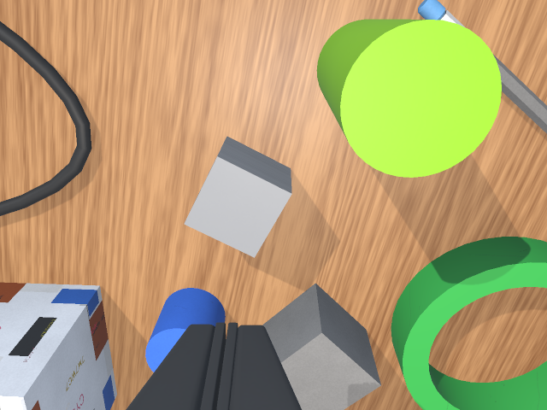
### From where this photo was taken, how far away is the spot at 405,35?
It's roughly 104 millimetres from the lens.

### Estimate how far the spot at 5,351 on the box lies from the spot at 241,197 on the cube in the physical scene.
Somewhere around 119 millimetres.

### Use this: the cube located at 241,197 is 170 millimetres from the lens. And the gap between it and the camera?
The camera is 170 millimetres from the cube located at 241,197.

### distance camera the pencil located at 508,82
It's 176 millimetres away.

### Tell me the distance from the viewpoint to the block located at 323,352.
189 millimetres.

